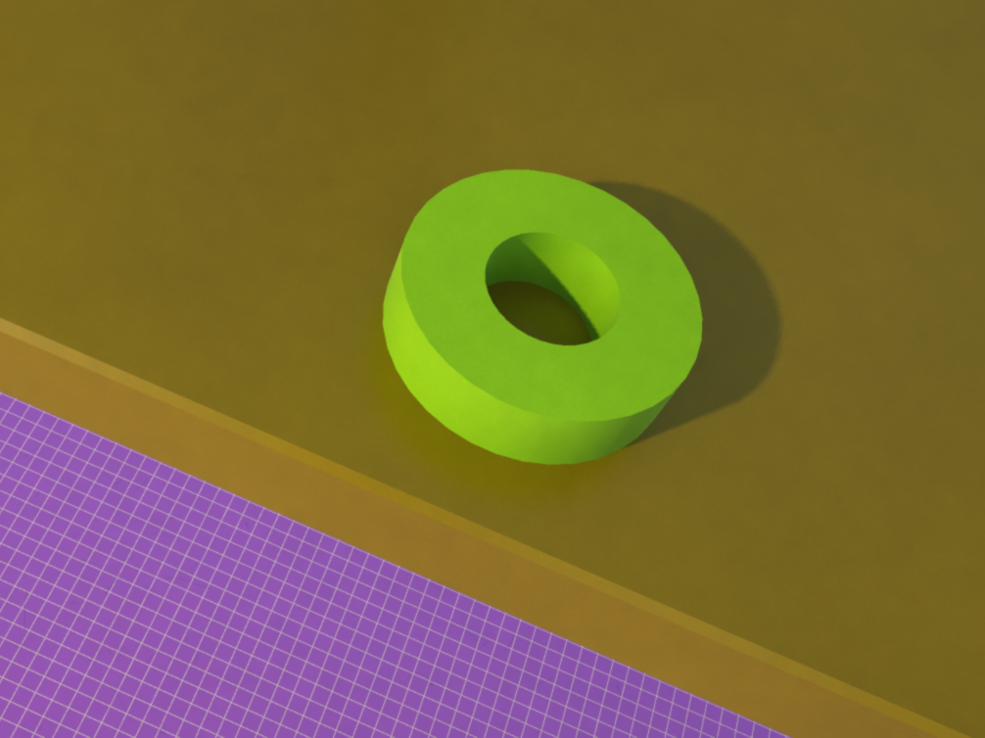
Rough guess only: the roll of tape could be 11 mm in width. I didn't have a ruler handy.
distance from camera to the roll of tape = 272 mm
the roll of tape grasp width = 68 mm
